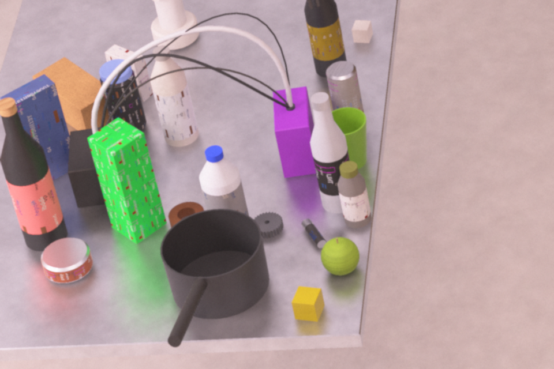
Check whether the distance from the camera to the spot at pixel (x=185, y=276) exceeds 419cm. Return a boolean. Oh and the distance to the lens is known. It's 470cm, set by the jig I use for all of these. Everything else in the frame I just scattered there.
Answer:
true
